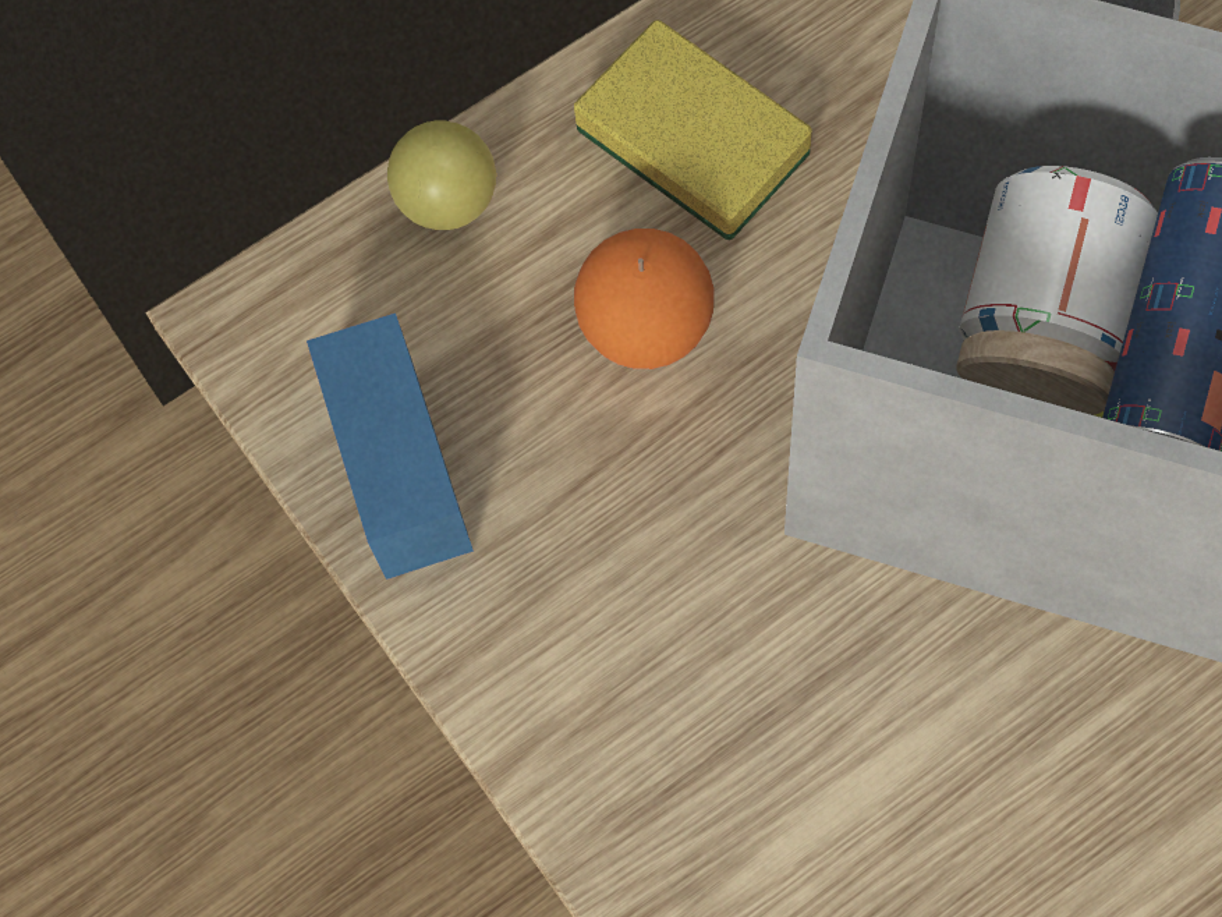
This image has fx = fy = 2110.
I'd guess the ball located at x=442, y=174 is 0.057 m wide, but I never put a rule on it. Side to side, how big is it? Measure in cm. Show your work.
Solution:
Distance ≈ 108.7 cm
Opposite edges: (388, 175), (495, 175)
Size in pixels = 495 - 388 = 107 px
True size = distance * size in pixels / focal length = 108.7 * 107 / 2110 = 5.5 cm
